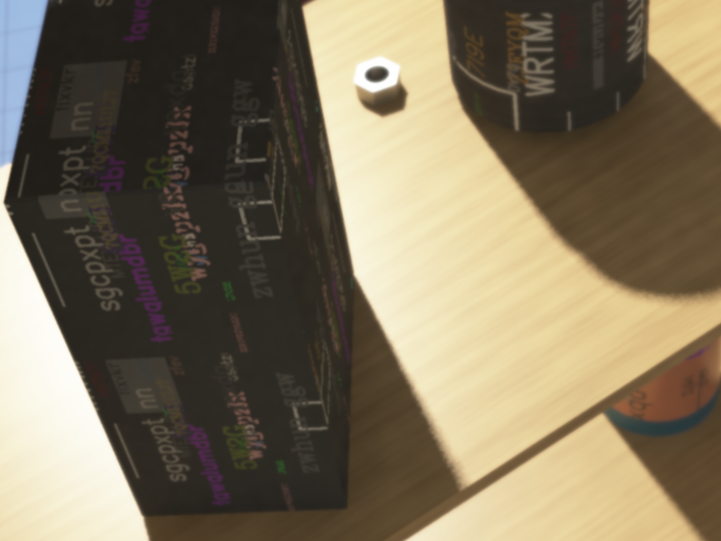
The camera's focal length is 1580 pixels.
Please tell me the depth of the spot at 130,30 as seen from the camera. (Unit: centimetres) 42.3 cm.
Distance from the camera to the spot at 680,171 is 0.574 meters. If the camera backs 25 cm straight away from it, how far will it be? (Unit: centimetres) 82.4 cm.
